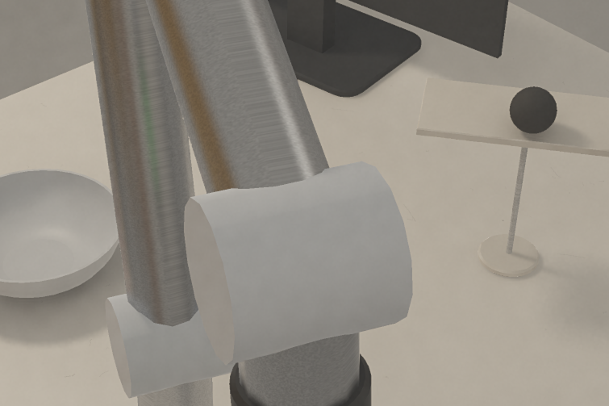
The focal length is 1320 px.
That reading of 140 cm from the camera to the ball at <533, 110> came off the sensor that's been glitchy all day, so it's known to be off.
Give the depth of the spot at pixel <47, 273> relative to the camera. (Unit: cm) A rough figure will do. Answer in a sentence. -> The distance from the camera to the spot at pixel <47, 273> is 131 cm.
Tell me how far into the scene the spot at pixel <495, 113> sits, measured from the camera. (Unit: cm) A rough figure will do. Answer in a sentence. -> In camera coordinates, the spot at pixel <495, 113> has a depth of 124 cm.
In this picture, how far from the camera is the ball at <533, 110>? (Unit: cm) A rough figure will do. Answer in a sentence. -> In camera coordinates, the ball at <533, 110> has a depth of 119 cm.
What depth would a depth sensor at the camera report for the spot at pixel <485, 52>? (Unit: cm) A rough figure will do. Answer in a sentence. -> The spot at pixel <485, 52> sits 151 cm from the camera.
